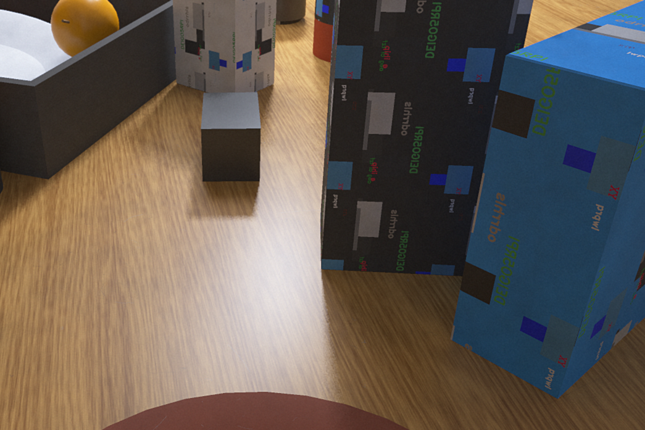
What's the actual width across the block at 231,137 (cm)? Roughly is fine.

4 cm

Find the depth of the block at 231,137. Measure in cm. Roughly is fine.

55 cm

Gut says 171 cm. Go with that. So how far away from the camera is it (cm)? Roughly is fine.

55 cm

